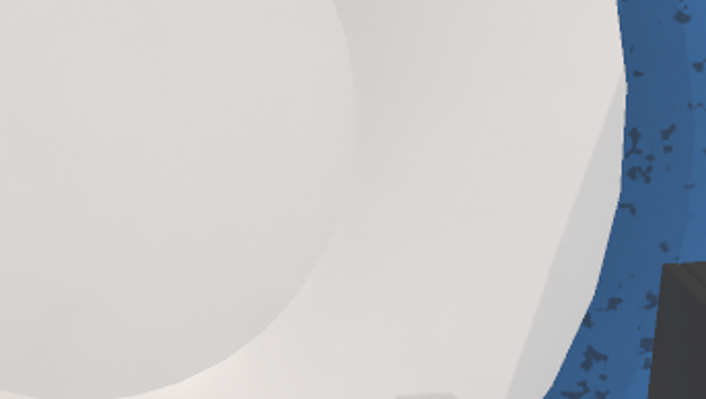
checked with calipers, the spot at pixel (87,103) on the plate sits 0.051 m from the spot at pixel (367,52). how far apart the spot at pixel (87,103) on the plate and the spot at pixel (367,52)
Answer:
0.051 m.
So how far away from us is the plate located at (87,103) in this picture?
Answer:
0.206 m.
